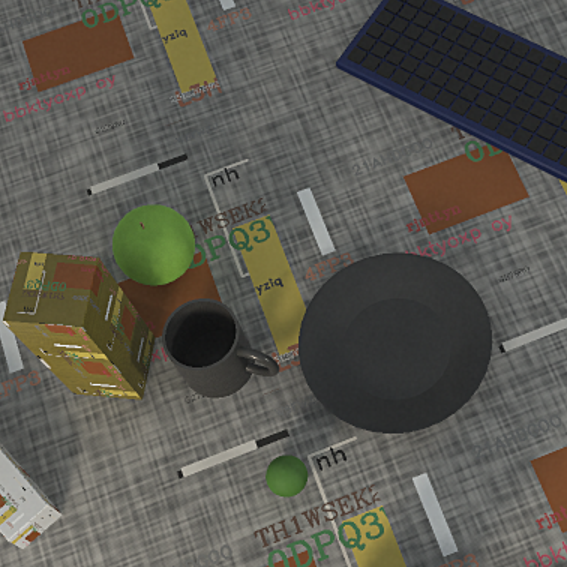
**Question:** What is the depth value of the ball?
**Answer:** Approximately 110.9 cm

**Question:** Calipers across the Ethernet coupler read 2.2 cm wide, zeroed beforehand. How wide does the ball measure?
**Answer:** Approximately 3.8 cm

